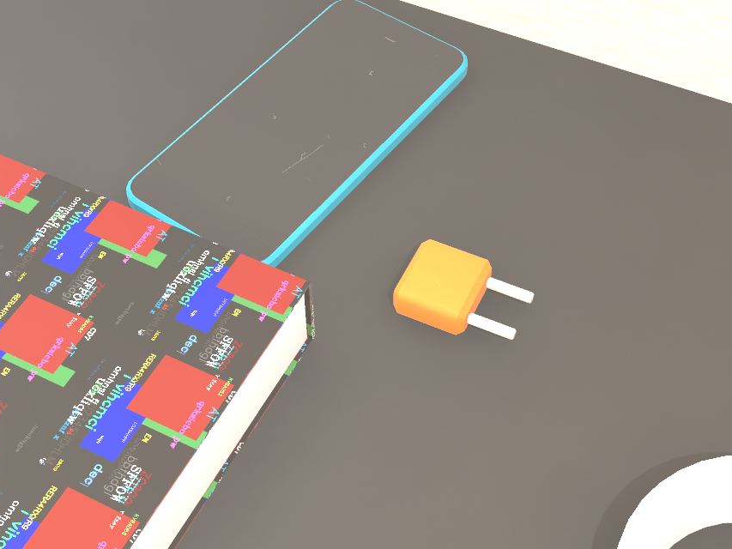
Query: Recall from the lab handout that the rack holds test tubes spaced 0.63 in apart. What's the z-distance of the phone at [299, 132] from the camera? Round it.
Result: Looks like 21 in.
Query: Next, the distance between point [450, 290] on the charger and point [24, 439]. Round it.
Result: I get 7 in.
